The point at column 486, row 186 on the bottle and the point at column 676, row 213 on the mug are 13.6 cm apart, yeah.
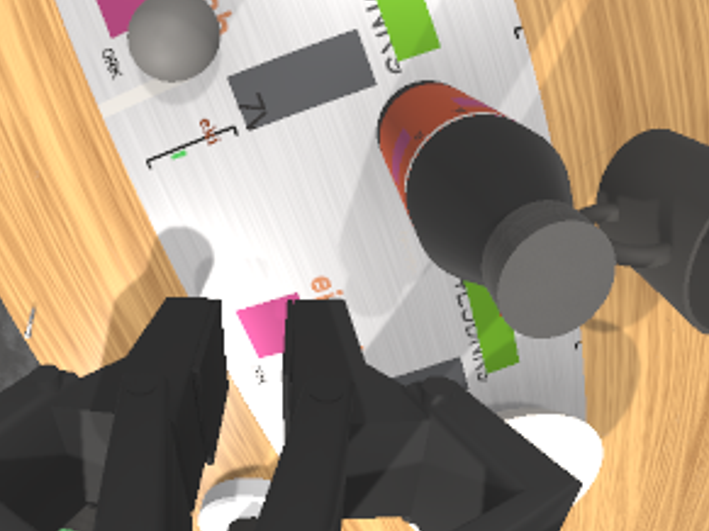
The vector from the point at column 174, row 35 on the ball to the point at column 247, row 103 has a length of 6 cm.
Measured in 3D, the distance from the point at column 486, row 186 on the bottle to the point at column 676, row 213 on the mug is 13.6 cm.
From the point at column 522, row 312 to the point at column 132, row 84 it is 21.4 cm.
